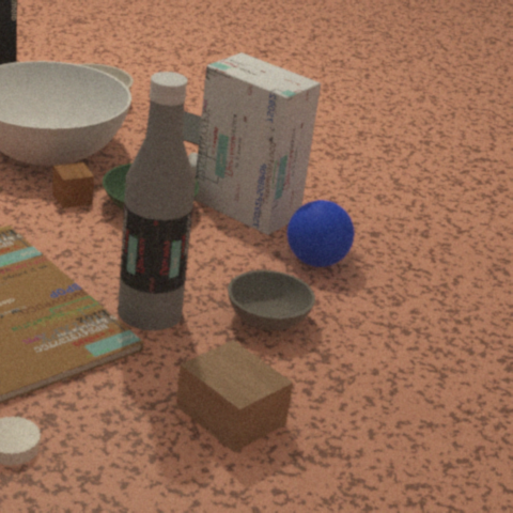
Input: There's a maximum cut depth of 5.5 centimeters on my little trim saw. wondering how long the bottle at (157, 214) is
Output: About 23 centimeters.
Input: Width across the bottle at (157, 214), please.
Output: About 6 centimeters.
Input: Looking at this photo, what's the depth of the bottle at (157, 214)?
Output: About 97 centimeters.
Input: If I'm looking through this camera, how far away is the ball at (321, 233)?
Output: About 111 centimeters.
